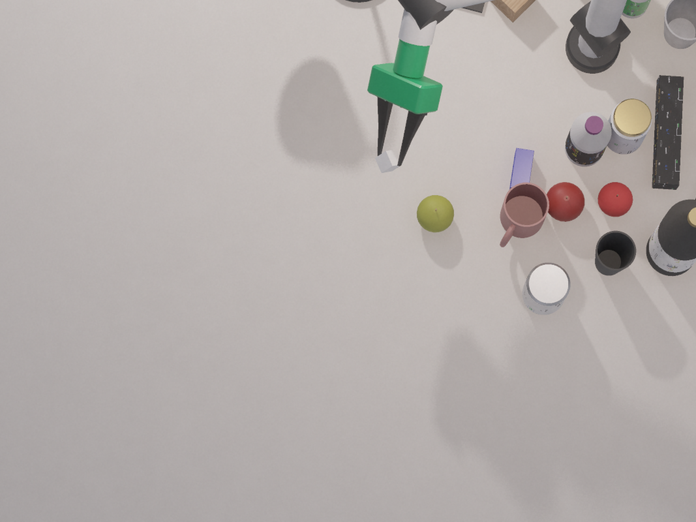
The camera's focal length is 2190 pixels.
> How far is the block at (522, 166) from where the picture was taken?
around 12.4 feet
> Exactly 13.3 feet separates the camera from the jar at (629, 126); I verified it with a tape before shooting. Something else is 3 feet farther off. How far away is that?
16.3 feet
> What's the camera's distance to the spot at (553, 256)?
around 13.7 feet
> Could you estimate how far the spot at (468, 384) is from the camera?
around 13.5 feet
